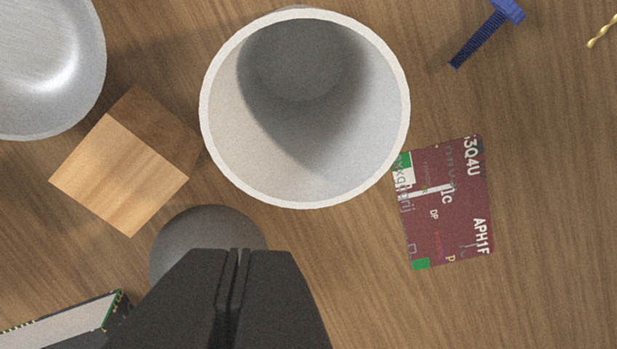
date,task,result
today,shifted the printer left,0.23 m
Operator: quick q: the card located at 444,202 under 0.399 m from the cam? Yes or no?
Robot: Yes
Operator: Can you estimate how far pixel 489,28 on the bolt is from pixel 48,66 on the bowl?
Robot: About 0.224 m
